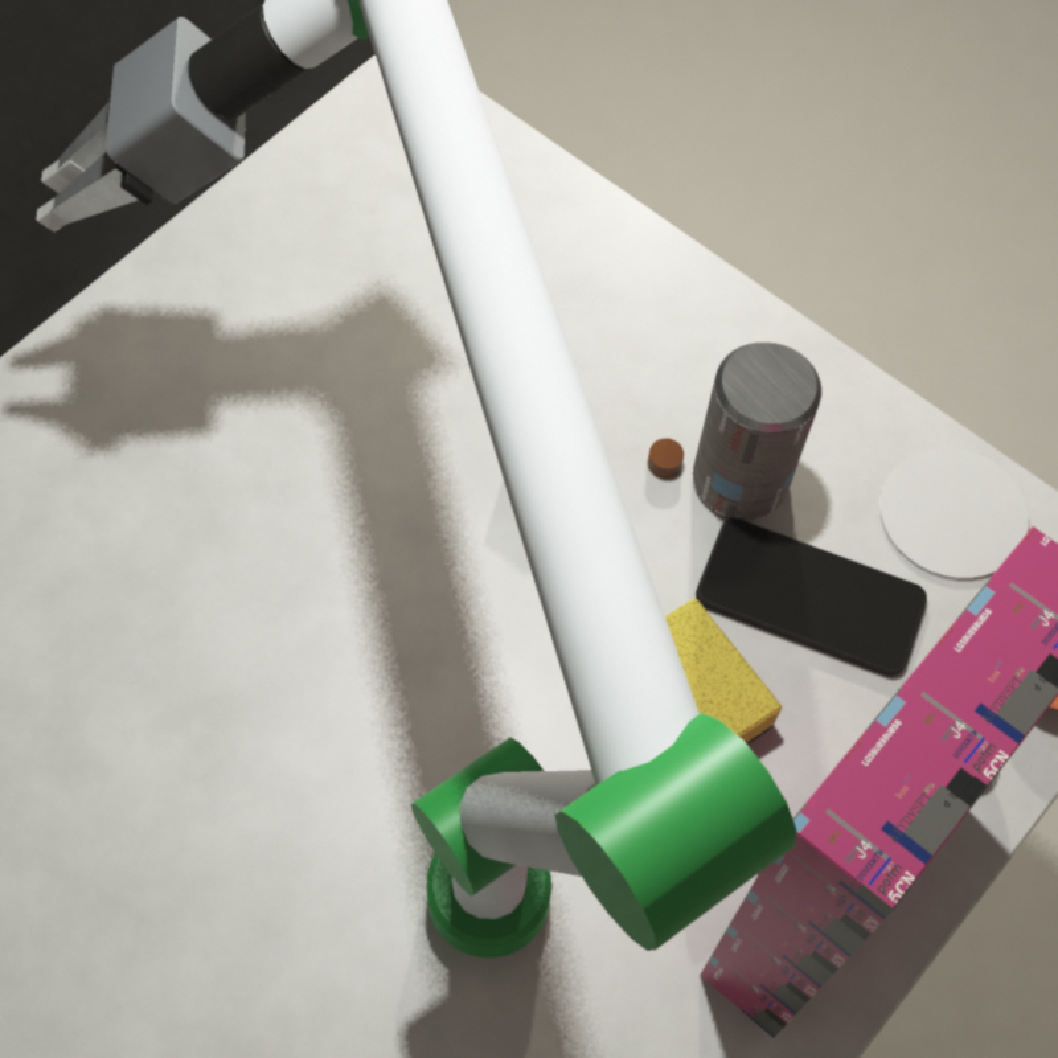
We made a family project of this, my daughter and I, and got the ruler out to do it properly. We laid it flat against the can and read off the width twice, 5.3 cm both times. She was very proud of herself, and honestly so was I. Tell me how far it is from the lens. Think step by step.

Real span = 5.3 cm (given)
Endpoints: (705, 418), (804, 443)
Span in the image = √((804 - 705)² + (443 - 418)²) = 102 px
Focal length ≈ 1610 px
Distance from the camera = focal length × real span / span in the image = 1610 × 5.3 / 102 = 83.7 cm
